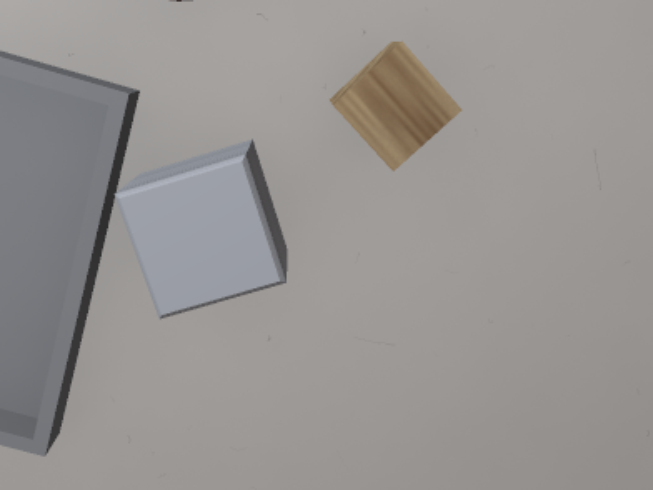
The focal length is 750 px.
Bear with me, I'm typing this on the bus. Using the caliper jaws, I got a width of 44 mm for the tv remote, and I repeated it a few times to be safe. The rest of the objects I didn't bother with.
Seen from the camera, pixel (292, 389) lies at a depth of 268 mm.
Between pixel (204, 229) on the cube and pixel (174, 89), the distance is 56 mm.
